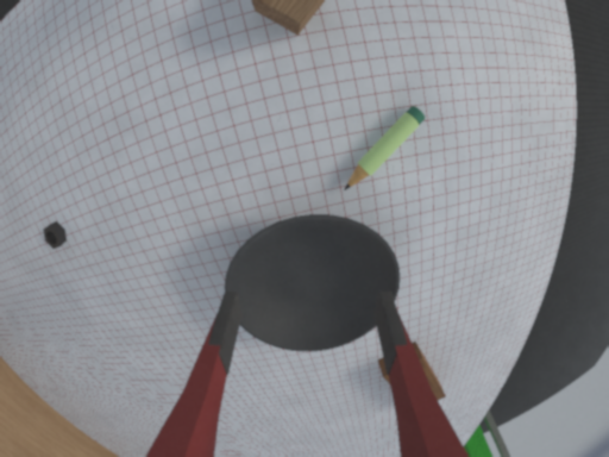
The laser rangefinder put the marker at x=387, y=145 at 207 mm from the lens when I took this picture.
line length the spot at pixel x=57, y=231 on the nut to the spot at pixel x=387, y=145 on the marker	333 mm
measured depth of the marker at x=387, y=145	207 mm
